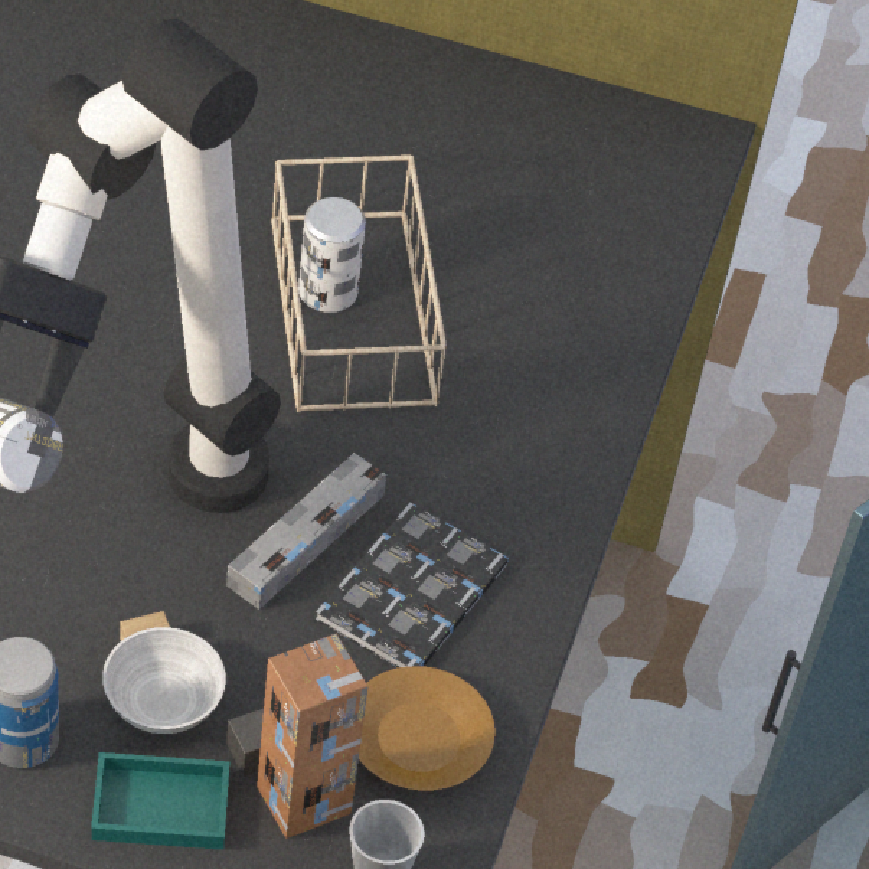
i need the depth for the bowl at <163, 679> roughly 2.9 m
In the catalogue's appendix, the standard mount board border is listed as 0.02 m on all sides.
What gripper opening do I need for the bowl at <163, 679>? roughly 0.12 m
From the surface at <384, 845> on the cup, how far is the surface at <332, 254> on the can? roughly 0.69 m
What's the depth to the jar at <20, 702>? roughly 2.74 m
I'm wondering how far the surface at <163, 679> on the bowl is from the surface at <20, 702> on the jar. roughly 0.2 m
